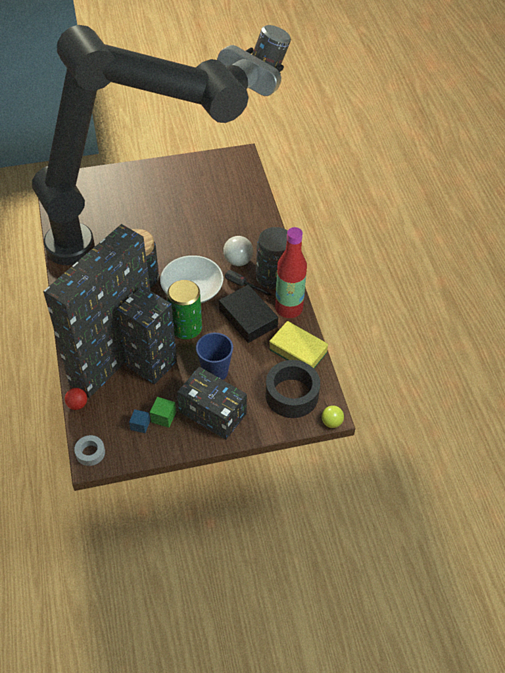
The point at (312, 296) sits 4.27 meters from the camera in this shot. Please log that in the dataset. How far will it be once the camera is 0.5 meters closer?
3.77 meters
